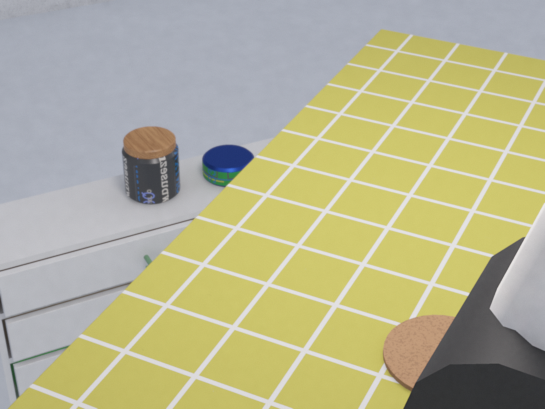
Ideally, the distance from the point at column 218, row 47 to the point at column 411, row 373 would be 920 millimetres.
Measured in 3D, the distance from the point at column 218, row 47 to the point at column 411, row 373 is 2507 millimetres.
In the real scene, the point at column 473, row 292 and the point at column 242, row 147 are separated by 1106 millimetres, point to point.
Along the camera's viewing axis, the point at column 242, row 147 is 1602 millimetres out.
